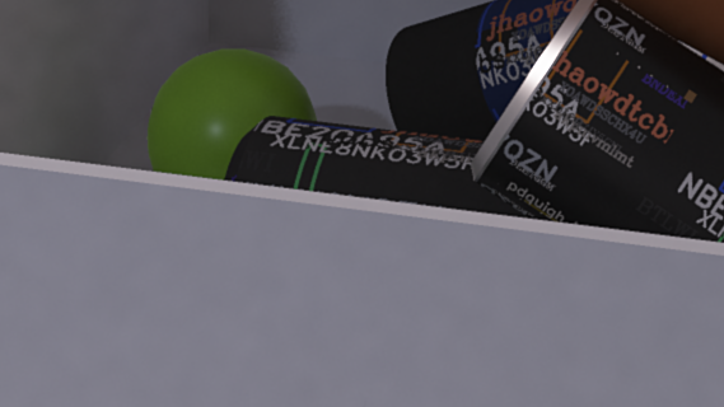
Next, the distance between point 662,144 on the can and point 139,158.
approx. 0.35 m
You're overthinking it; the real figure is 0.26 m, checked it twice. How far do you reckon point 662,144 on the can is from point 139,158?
0.26 m
